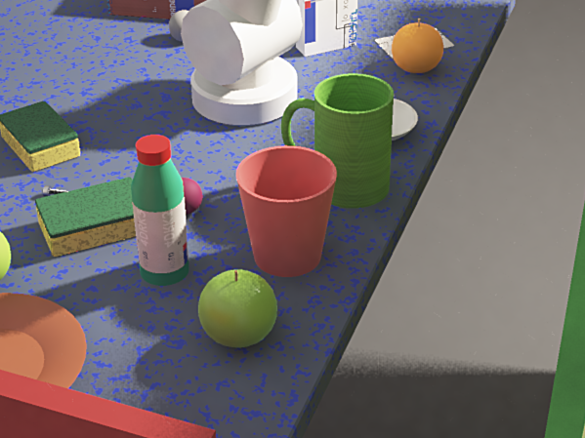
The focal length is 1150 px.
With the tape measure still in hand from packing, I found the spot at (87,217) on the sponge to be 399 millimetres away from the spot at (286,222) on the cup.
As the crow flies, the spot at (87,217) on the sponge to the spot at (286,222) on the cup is 399 millimetres.
